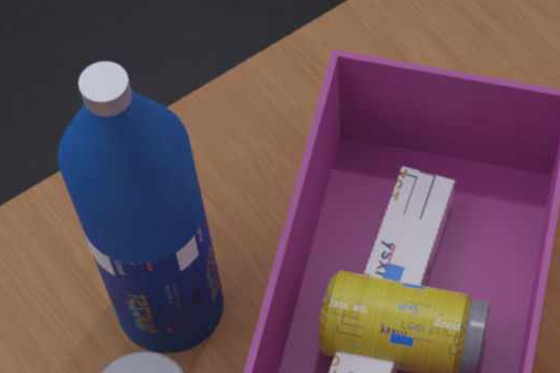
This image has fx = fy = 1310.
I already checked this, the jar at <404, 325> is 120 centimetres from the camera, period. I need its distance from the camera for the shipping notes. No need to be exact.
120 centimetres
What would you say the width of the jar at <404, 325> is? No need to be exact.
8 centimetres
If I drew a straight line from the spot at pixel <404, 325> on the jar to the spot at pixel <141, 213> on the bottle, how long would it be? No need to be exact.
28 centimetres
